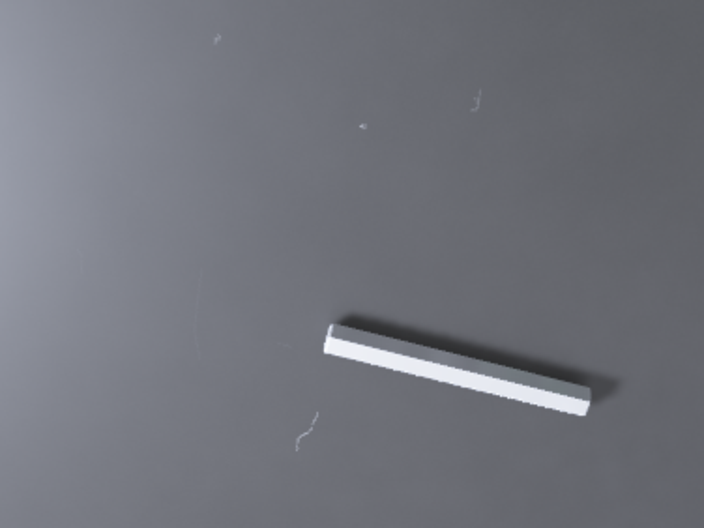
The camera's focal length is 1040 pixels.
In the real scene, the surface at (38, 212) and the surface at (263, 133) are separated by 5.4 cm, point to point.
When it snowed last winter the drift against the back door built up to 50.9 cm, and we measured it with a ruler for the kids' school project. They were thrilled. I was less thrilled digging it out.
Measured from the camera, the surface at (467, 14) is 21.5 cm away.
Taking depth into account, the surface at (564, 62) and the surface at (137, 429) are 13.3 cm apart.
